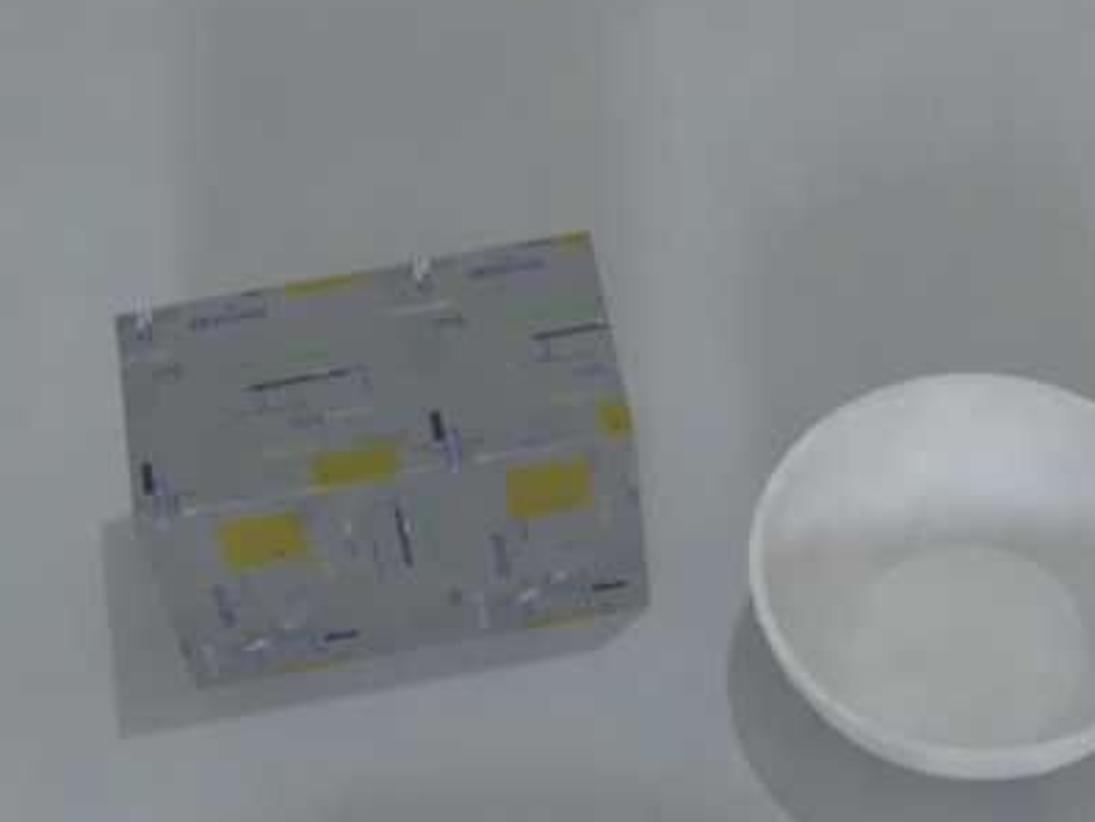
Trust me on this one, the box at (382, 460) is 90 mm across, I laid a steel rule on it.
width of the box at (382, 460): 90 mm
